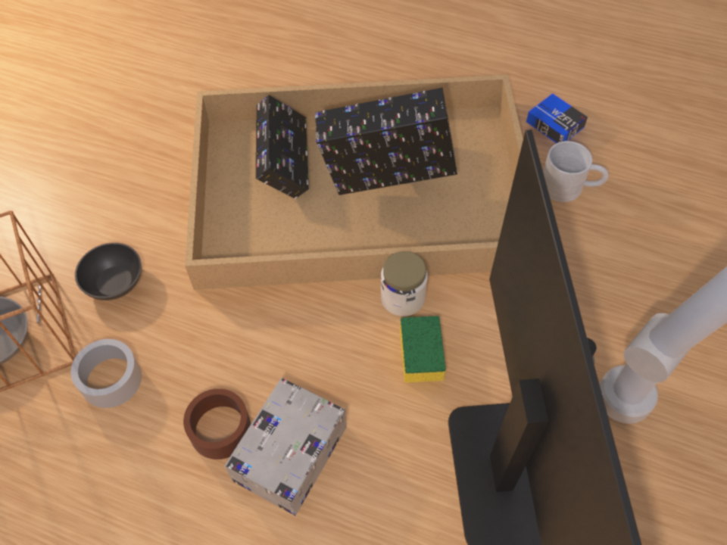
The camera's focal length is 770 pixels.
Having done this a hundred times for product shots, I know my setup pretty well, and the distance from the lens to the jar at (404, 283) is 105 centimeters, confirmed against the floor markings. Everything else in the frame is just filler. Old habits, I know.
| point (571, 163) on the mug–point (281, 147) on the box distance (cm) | 46 |
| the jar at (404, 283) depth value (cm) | 105 |
